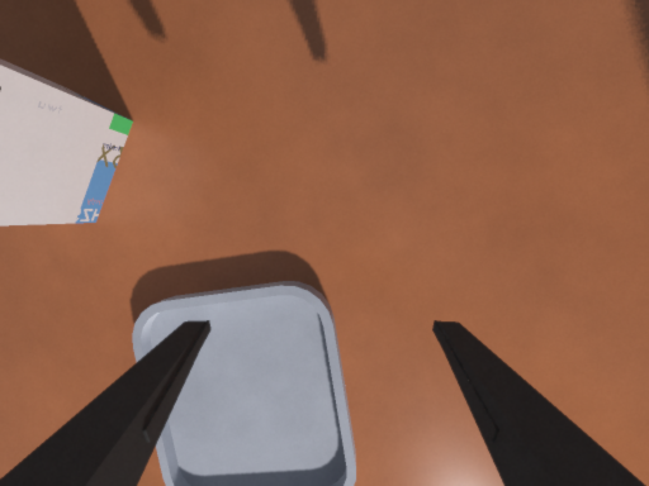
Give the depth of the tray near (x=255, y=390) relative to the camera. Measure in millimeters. 184
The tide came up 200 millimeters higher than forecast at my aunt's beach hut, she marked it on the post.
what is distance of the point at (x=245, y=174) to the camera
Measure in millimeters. 173
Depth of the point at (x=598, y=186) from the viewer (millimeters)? 154
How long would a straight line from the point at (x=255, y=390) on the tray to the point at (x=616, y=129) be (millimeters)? 262
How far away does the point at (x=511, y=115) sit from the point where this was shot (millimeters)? 155
